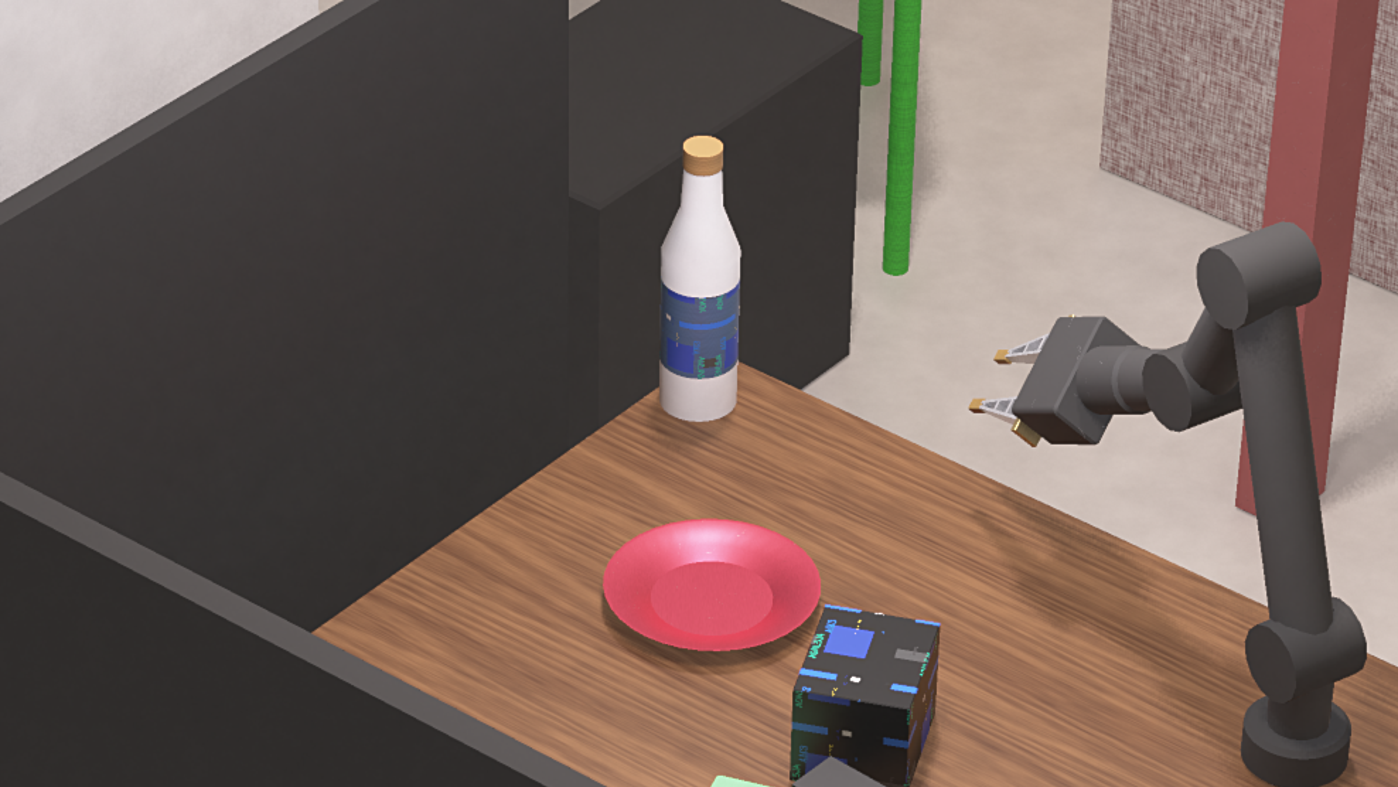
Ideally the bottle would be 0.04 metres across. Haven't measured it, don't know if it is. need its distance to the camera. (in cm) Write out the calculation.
Physical span ≈ 5.9 cm
Opposite edges: (660, 278), (738, 279)
Apparent span = √((738 − 660)² + (279 − 278)²) = 78 px
Focal length ≈ 5130 px
Distance from the camera = focal length × physical span / apparent span = 5130 × 5.9 / 78 = 388.0 cm
